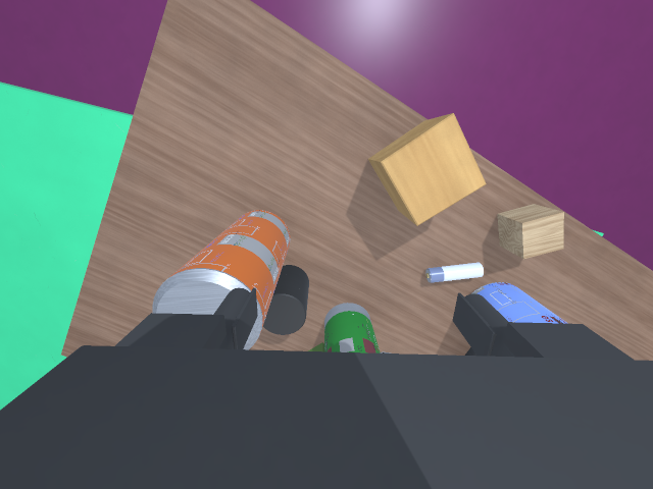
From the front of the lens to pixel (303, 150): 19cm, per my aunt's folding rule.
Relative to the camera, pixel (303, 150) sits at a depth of 19cm.
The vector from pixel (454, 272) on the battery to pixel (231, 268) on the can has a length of 17cm.
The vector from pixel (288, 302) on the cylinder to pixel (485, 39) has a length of 89cm.
